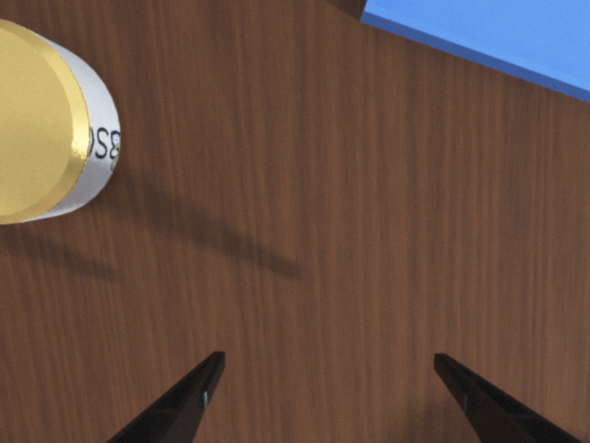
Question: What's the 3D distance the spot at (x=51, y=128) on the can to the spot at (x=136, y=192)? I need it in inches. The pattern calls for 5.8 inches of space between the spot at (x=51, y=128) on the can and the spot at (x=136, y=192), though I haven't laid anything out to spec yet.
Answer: 1.9 inches.

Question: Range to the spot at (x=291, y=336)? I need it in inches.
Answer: 7.6 inches.

